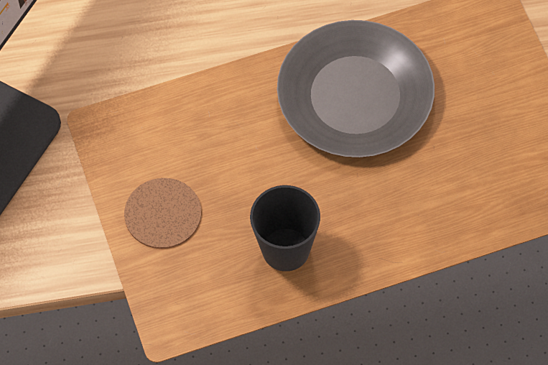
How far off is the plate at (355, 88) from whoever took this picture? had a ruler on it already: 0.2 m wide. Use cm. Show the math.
Actual size ≈ 20.0 cm (from the question)
Edges: (277, 88), (434, 88)
Apparent size = 434 − 277 = 157 px
Focal length ≈ 1920 px
Distance = focal length × actual size ÷ apparent size = 1920 × 20.0 ÷ 157 = 244.6 cm
